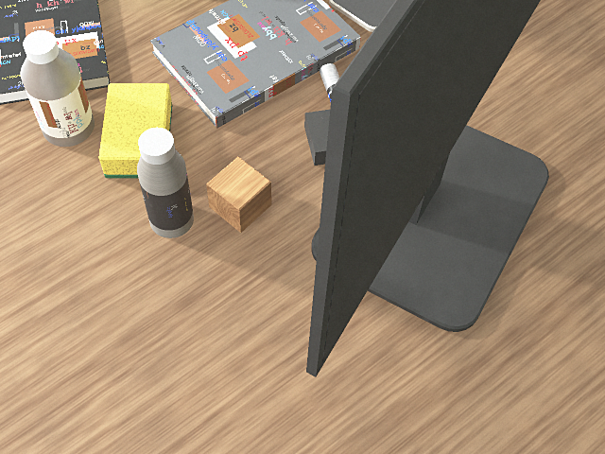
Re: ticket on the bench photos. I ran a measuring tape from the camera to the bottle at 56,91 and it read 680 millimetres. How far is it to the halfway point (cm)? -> 34 centimeters.
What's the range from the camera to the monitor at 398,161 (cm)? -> 42.9 centimeters.
